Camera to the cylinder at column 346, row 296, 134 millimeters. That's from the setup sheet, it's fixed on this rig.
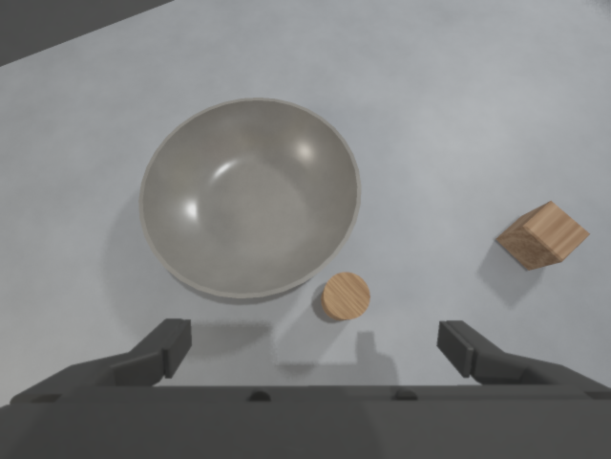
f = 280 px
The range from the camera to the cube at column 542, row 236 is 147 millimeters.
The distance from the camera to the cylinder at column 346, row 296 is 134 millimeters.
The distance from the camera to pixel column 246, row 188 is 181 millimeters.
